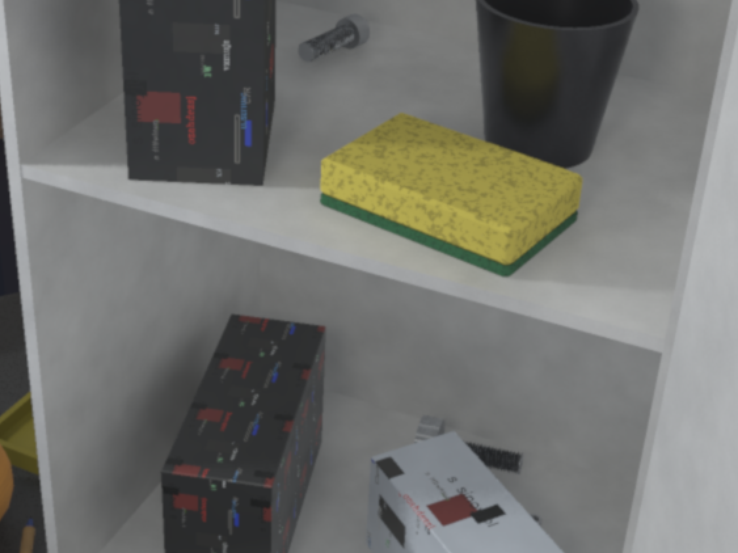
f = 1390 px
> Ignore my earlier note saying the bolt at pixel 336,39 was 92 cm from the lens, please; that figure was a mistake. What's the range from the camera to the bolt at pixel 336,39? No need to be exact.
The scene depth at the bolt at pixel 336,39 is 81 cm.
